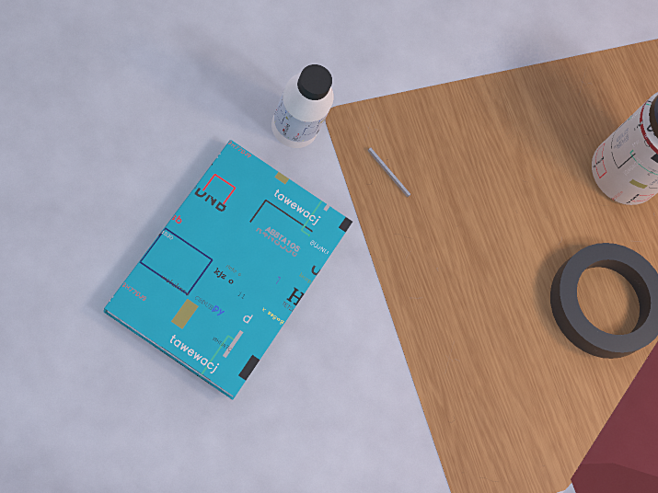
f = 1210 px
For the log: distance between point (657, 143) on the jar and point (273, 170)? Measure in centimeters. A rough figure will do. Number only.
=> 36
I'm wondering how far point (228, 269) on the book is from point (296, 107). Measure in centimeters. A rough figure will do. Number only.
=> 16
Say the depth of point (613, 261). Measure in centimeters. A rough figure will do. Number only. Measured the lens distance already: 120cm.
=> 120
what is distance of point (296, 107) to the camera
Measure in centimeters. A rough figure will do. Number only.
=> 112
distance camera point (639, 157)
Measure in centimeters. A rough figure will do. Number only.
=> 116
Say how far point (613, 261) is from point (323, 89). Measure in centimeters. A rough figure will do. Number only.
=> 34
